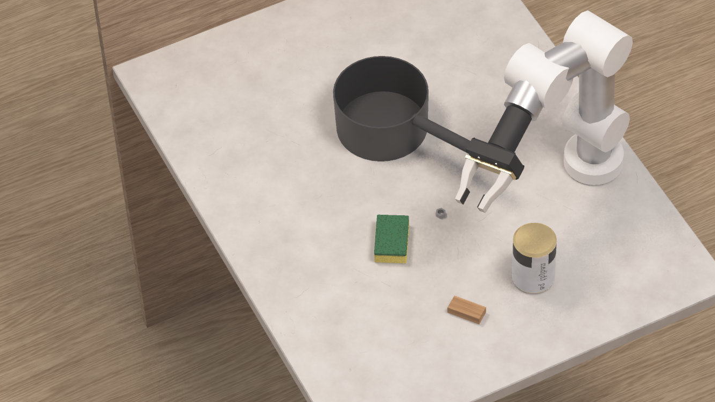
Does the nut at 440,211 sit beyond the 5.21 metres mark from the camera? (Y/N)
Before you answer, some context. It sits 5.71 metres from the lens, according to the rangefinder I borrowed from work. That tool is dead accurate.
Y
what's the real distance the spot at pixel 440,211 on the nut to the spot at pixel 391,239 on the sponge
0.14 metres
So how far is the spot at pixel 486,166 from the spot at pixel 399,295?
0.35 metres
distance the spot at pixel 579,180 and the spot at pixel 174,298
1.39 metres
